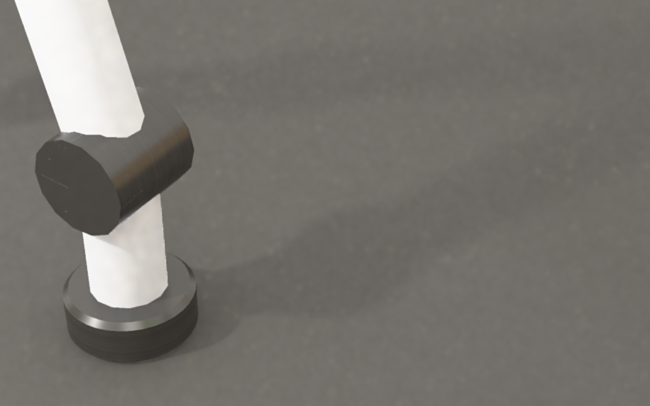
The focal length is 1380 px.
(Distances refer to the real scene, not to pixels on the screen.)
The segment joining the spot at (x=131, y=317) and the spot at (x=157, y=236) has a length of 5.8 centimetres.
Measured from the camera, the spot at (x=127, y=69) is 85.6 centimetres away.
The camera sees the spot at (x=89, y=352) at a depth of 93.2 centimetres.
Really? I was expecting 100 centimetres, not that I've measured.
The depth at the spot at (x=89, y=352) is 93.2 centimetres.
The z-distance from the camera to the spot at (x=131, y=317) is 91.7 centimetres.
